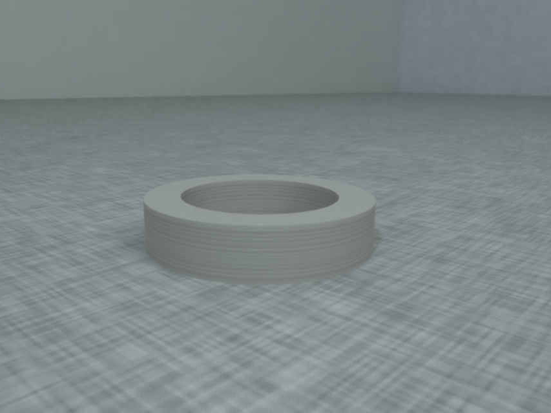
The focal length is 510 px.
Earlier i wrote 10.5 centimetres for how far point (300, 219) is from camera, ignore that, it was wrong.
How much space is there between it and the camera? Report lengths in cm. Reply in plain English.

About 20.4 centimetres.

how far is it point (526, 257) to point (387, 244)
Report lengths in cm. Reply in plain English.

6.2 centimetres

